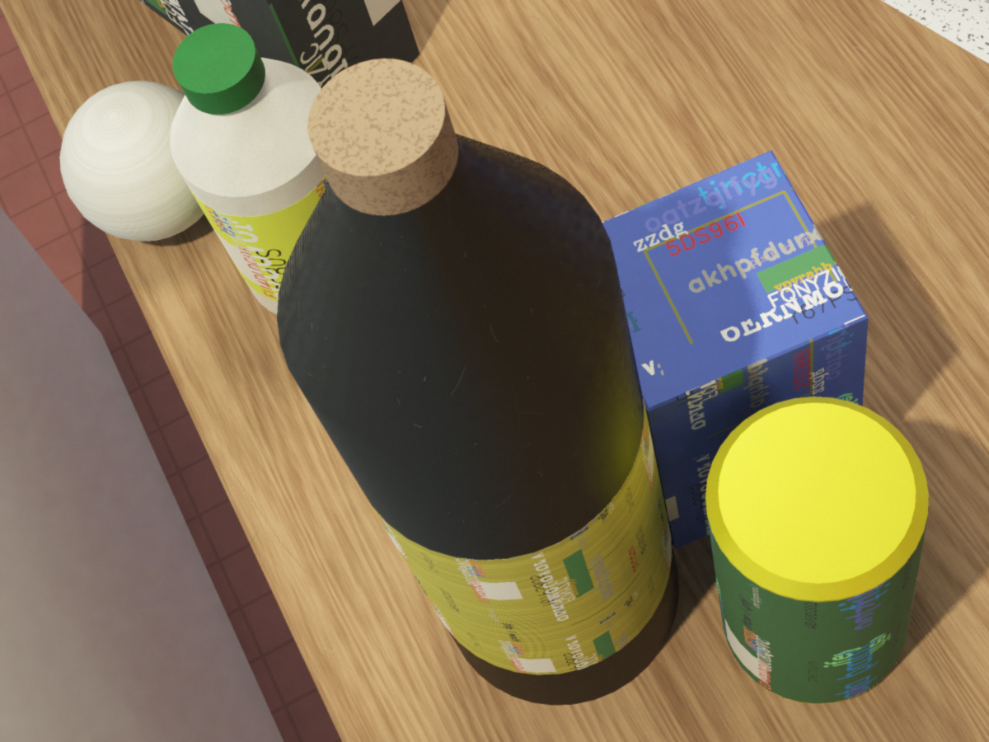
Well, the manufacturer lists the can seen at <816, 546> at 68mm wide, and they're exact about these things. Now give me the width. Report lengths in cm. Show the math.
Real size = 6.8 cm, as given
Answer: 6.8 cm
